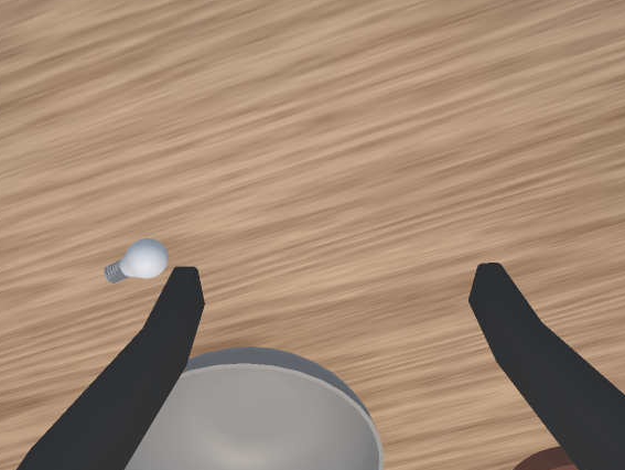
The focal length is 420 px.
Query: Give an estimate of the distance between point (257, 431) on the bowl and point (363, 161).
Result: 9 inches
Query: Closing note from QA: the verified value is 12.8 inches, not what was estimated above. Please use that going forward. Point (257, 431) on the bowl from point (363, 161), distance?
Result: 12.8 inches
